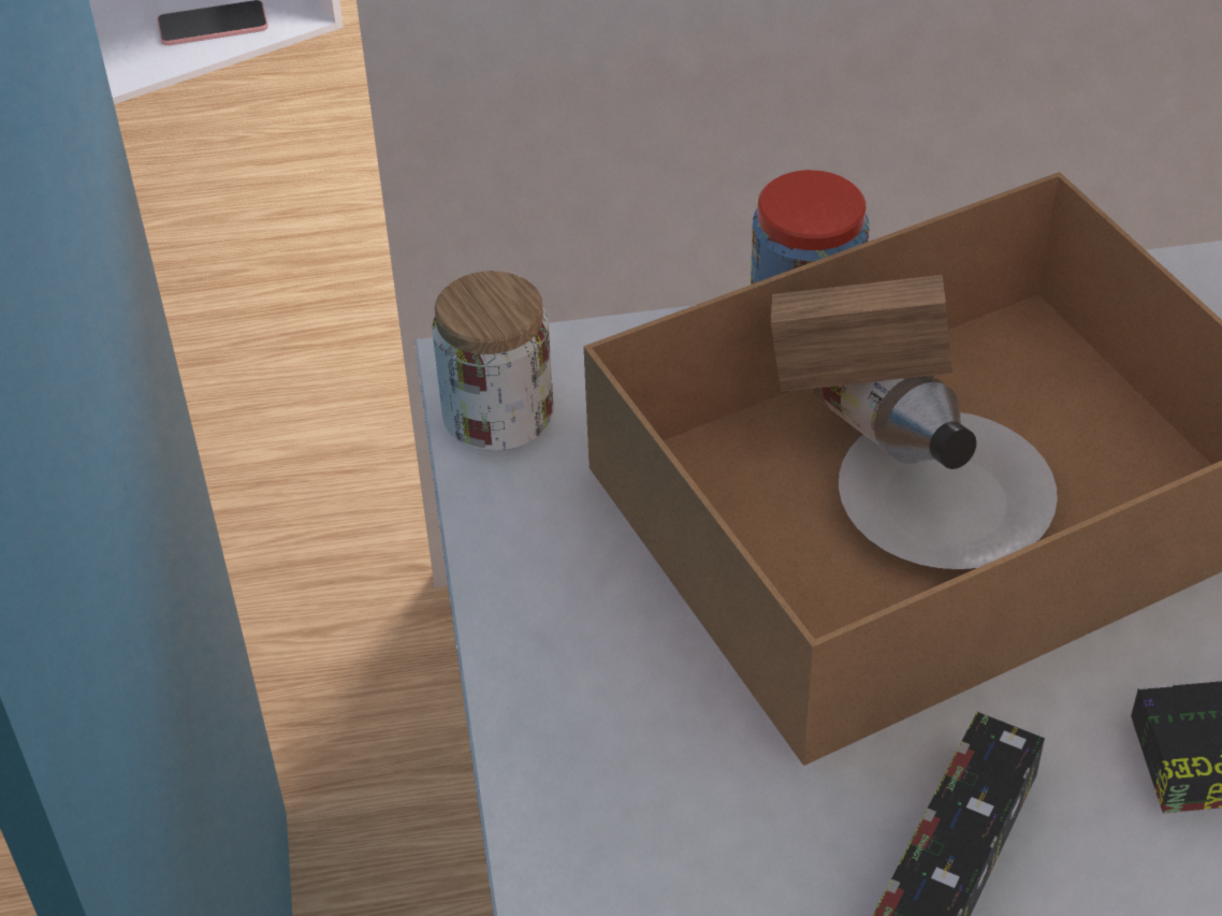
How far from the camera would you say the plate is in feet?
4.7 feet.
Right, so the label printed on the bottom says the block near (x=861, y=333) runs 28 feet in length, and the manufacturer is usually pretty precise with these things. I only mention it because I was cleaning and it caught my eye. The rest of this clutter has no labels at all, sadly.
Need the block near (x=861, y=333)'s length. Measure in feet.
That 28 feet doesn't fit this picture. I'd estimate 0.4 feet.
